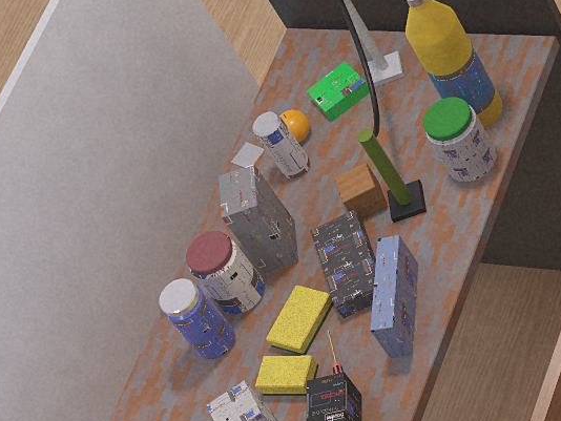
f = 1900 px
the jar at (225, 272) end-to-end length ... 0.15 meters
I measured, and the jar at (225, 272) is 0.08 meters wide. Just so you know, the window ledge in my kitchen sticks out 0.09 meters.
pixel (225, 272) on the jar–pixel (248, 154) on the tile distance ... 0.34 meters
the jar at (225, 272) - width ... 0.08 meters
